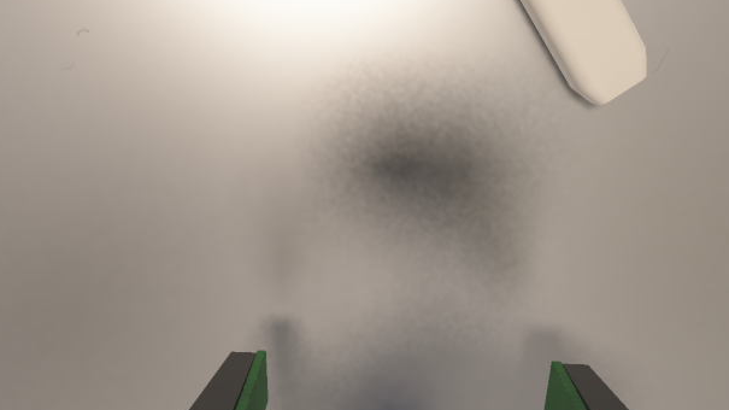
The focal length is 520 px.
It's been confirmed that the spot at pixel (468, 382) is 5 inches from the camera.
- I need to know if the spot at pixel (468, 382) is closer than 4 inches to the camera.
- No
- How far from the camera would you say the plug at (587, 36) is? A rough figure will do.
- ~4 inches
